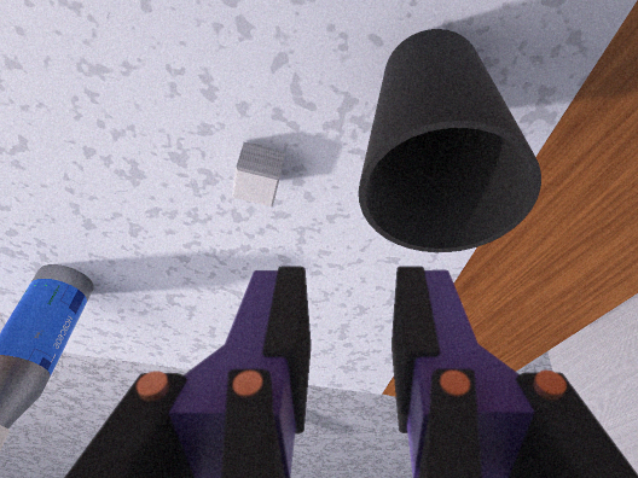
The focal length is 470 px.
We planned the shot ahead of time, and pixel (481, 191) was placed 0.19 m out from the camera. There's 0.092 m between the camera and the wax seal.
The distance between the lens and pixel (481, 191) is 0.19 m.
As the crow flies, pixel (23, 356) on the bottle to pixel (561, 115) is 0.348 m.
